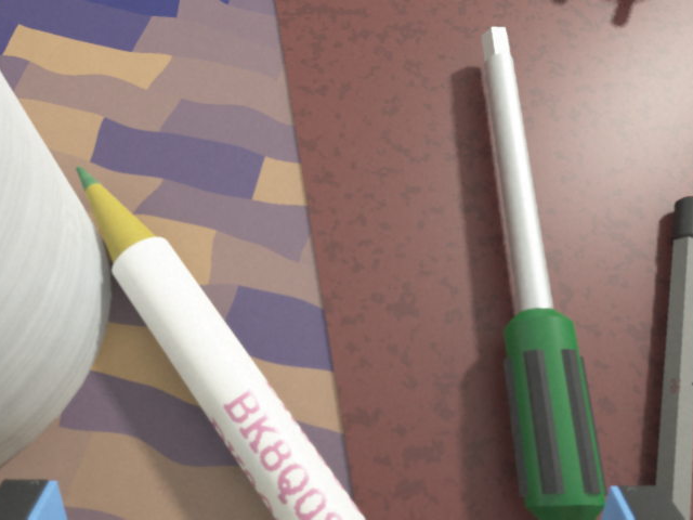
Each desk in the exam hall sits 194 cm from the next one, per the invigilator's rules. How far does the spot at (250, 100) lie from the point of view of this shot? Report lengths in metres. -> Roughly 0.16 m
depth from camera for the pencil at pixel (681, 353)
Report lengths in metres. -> Roughly 0.132 m
